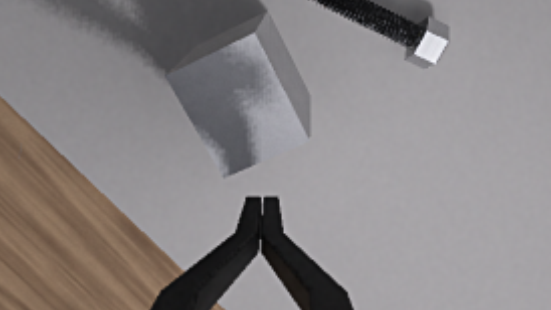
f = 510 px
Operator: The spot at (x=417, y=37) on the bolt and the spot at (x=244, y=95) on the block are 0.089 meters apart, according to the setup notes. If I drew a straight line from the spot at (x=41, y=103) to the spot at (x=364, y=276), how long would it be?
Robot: I get 0.205 meters.
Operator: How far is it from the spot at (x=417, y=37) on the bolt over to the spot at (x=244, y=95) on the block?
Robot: It comes to 0.089 meters.
